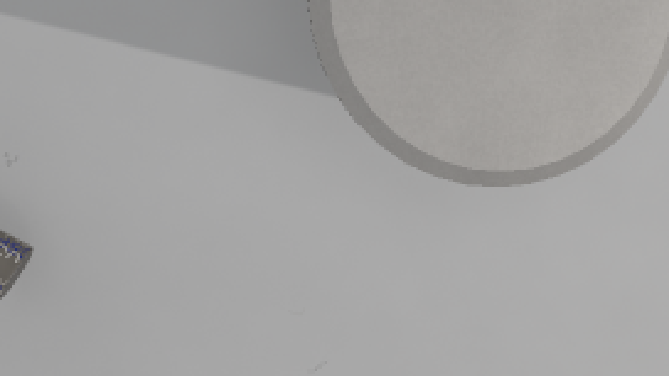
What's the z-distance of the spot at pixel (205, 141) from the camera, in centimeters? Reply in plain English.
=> I'd estimate 30 cm.
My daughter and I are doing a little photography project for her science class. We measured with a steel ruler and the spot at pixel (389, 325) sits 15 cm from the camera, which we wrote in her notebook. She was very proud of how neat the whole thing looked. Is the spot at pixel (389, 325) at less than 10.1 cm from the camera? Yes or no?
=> No
